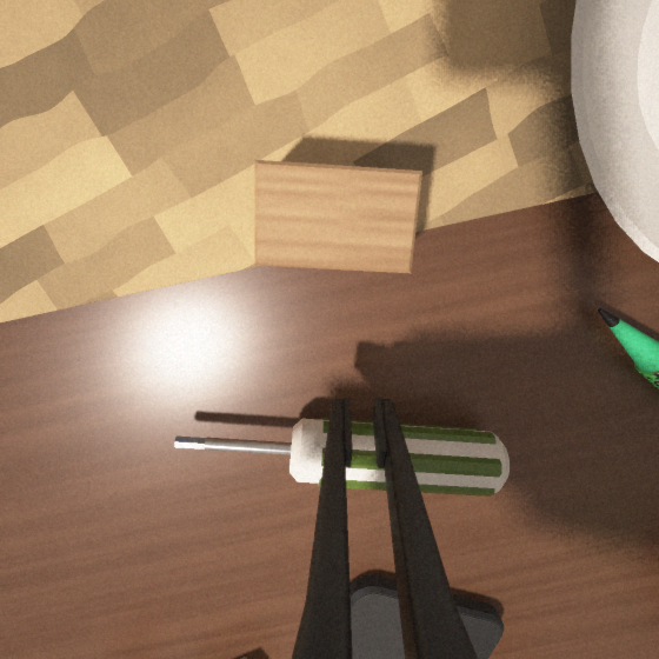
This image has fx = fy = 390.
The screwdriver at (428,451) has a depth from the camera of 127 mm.
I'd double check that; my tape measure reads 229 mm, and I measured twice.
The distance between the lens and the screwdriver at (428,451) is 229 mm.
